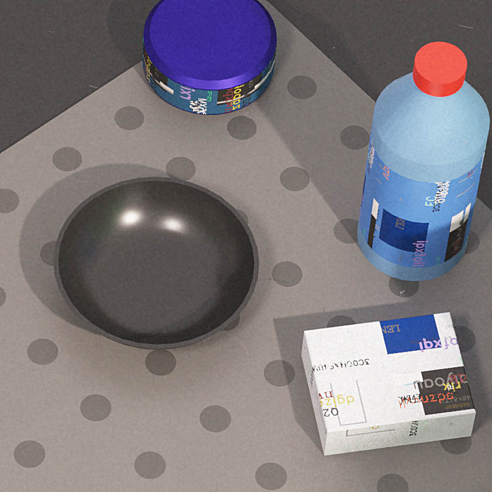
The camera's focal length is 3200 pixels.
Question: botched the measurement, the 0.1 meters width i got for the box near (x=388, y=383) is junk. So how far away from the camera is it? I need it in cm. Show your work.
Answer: Actual span ≈ 9.2 cm
Endpoints: (310, 393), (465, 373)
Span in the image = √((465 - 310)² + (393 - 373)²) = 156 px
Depth = focal length × actual span / span in the image = 3200 × 9.2 / 156 = 188.7 cm
